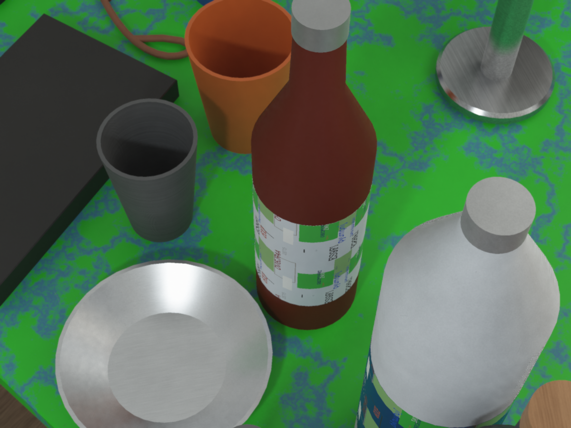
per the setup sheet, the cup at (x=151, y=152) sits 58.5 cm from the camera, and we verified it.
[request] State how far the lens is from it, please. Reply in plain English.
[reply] Relative to the camera, the cup at (x=151, y=152) sits at a depth of 58.5 cm.
